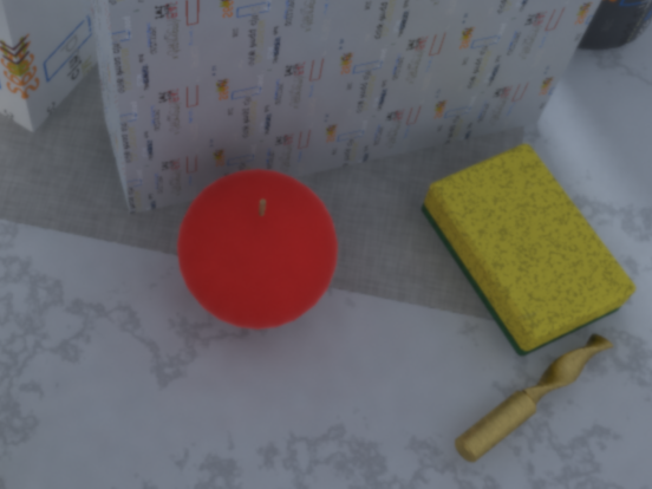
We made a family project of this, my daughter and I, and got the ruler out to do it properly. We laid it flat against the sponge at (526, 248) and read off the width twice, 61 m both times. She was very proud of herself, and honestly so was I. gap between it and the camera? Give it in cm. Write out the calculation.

61 m can't be right, so I'll go by the picture.
Real size ≈ 6.1 cm
Opposite edges: (470, 282), (579, 210)
Size in the image = √((579 - 470)² + (282 - 210)²) = 131 px
Focal length ≈ 1050 px
Distance = focal length · real size / size in the image = 1050 · 6.1 / 131 = 48.9 cm
